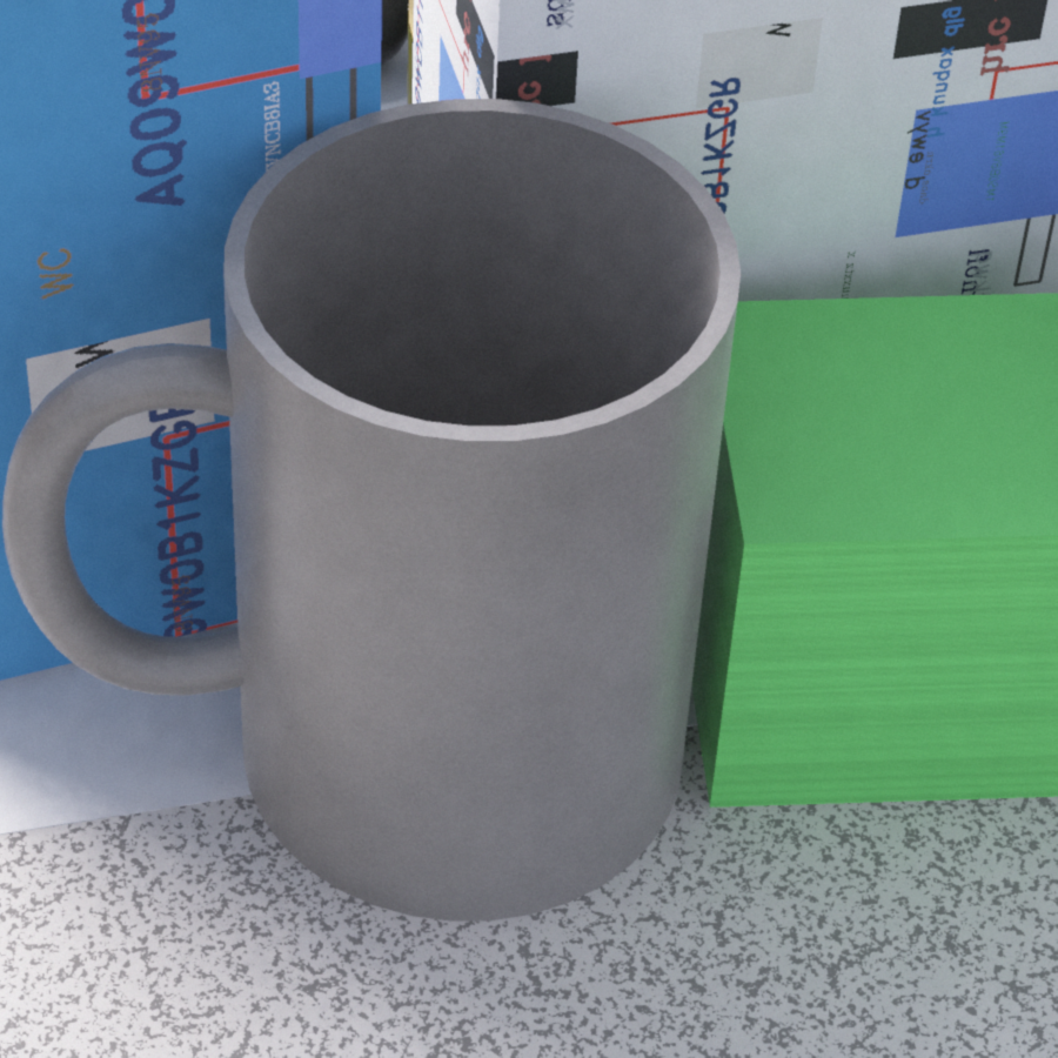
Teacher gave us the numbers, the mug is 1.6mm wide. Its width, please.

About 108mm, going by the photo. Is 1.6mm a typo?

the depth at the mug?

Looks like 455mm.

